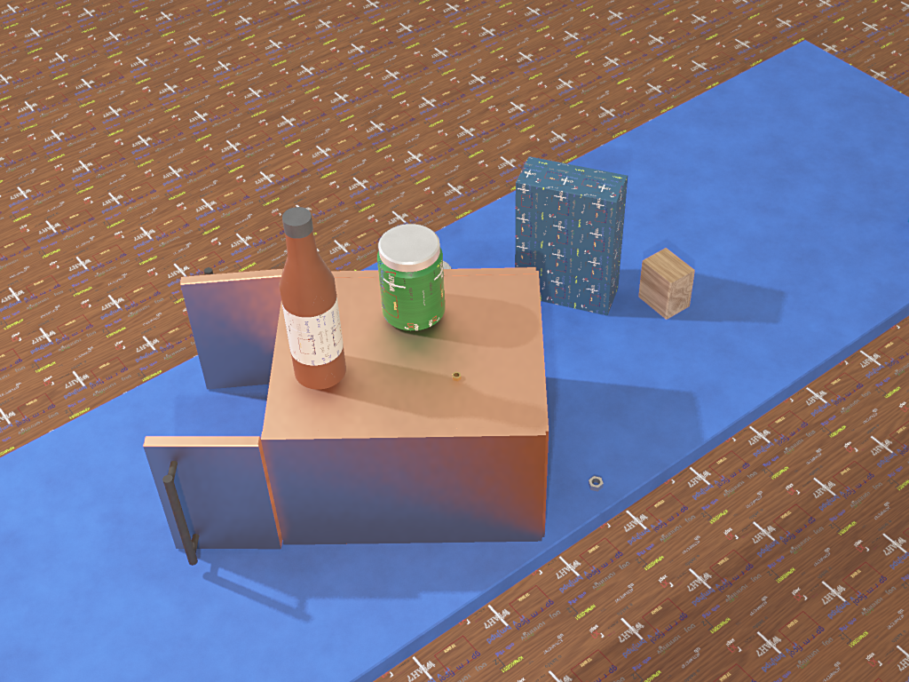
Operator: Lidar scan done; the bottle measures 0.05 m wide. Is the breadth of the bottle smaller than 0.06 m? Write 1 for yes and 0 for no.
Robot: 1
